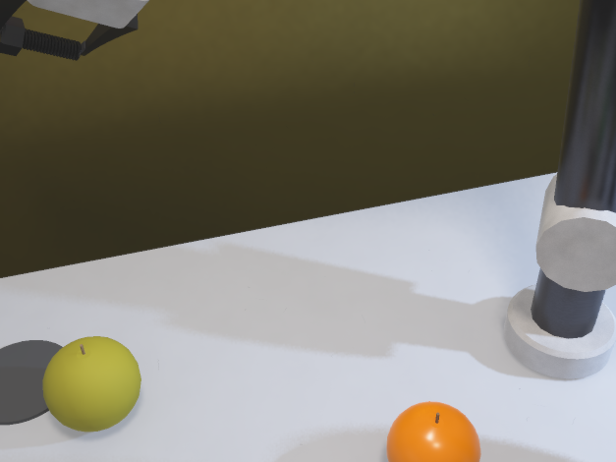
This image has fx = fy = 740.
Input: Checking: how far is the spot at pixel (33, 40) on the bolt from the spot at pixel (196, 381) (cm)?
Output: 36 cm
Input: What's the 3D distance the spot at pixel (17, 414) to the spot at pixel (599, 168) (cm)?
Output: 53.8 cm
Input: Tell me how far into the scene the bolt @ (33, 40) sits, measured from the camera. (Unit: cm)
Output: 70.7 cm
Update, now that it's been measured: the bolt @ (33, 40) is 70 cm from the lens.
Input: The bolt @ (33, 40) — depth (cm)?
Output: 70 cm
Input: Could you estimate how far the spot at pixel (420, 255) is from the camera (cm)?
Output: 82.3 cm
